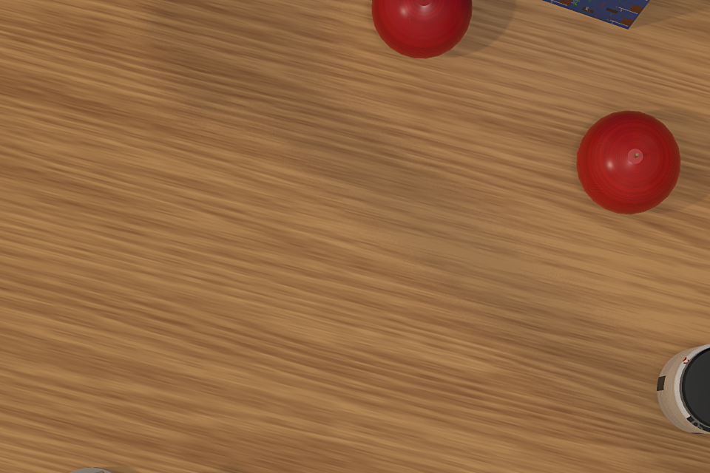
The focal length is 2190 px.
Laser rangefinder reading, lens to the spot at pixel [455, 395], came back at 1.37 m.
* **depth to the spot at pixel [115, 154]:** 1.38 m.
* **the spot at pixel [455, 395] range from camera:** 1.37 m.
